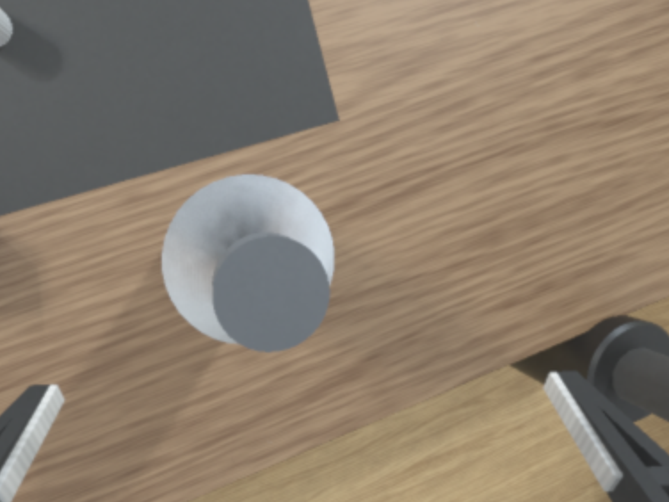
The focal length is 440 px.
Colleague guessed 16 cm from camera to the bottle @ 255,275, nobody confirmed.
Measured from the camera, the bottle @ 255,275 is 11 cm away.
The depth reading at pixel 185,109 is 28 cm.
